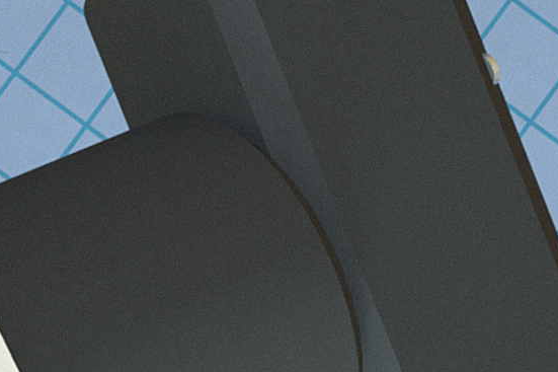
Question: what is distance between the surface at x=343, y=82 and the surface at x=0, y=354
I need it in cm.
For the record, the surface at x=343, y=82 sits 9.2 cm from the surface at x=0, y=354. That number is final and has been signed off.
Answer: 9.2

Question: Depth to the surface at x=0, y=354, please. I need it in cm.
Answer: 55

